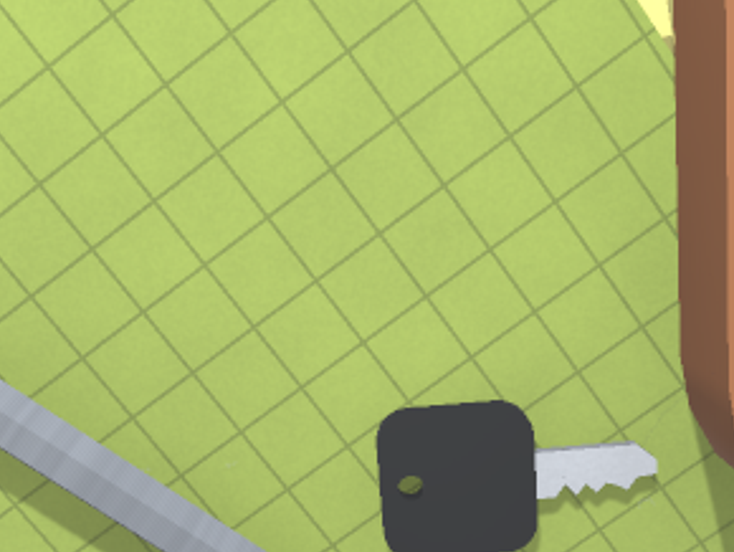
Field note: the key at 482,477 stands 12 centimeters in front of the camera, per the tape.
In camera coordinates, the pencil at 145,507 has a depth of 11 centimeters.
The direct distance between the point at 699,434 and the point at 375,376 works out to 5 centimeters.
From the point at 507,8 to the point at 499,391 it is 5 centimeters.
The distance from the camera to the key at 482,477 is 12 centimeters.
